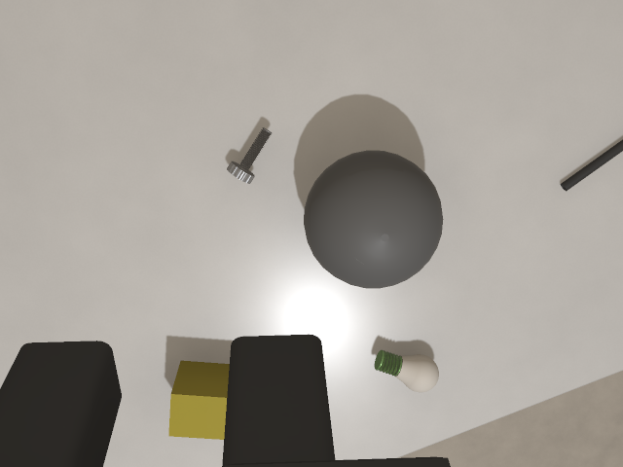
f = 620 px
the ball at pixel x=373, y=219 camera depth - 27 centimetres.
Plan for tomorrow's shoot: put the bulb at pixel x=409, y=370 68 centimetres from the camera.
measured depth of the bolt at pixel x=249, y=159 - 32 centimetres.
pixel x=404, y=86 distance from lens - 32 centimetres.
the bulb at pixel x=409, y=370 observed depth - 34 centimetres.
